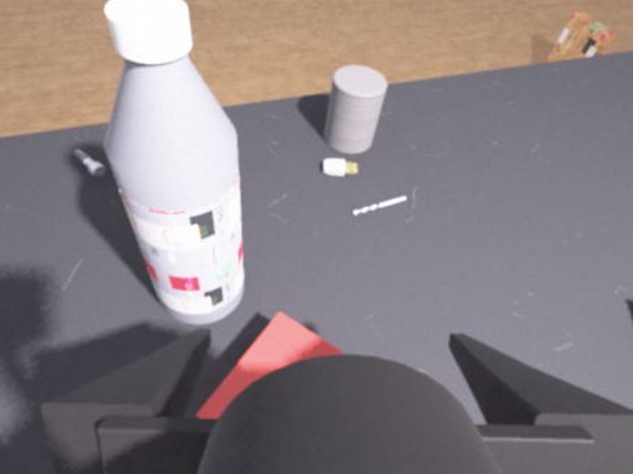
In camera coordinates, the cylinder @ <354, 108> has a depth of 39.4 centimetres.
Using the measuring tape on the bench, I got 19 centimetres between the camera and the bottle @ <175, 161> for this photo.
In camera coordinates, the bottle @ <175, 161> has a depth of 19 centimetres.
